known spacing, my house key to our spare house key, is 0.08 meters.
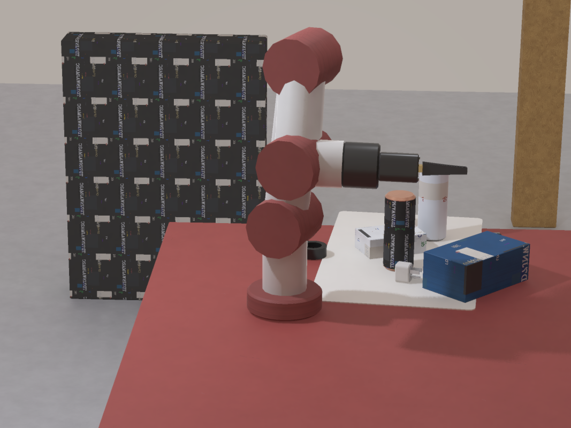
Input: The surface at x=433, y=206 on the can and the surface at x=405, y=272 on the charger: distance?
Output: I'd say 0.23 meters.
